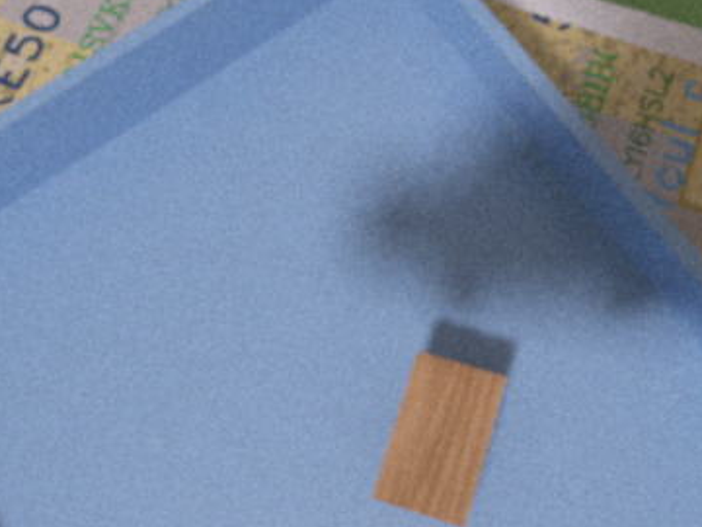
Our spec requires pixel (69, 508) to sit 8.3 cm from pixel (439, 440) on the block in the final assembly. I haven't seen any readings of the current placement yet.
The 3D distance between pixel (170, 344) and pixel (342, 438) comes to 5.6 cm.
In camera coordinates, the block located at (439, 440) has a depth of 18.8 cm.
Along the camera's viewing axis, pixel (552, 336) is 20.5 cm out.
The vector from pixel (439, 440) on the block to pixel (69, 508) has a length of 10.2 cm.
